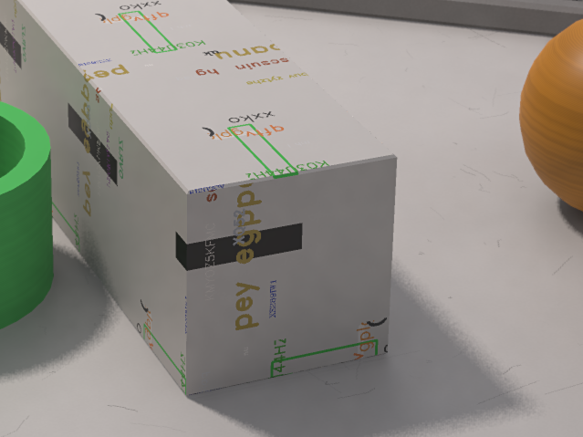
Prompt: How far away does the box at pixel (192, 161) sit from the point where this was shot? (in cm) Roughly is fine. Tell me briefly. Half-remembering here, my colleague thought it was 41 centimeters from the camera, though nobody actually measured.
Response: 69 centimeters from the camera.

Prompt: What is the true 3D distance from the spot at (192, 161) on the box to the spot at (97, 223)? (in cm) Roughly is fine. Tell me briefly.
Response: I'd say 8 centimeters.

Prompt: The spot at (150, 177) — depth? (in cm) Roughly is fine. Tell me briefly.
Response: It's about 70 centimeters away.

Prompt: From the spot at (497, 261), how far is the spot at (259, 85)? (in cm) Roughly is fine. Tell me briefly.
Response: 11 centimeters

